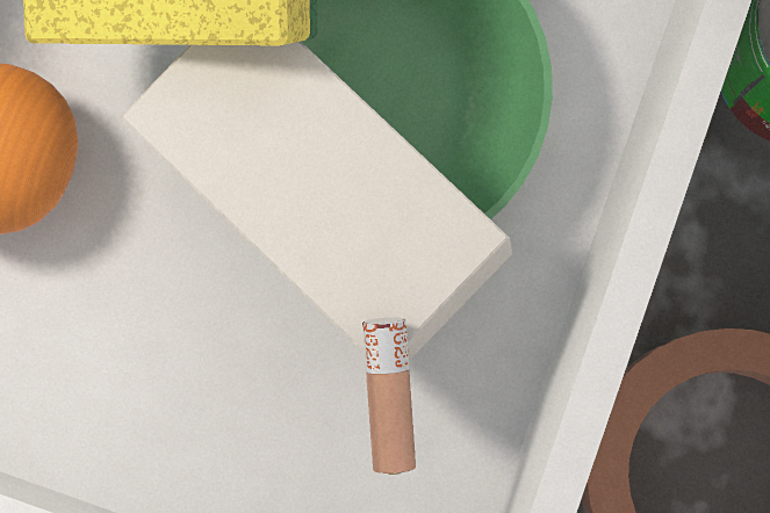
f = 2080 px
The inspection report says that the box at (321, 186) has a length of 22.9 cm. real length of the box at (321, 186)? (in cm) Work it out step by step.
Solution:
Actual size = 22.9 cm (your figure)
So the length is 22.9 cm.
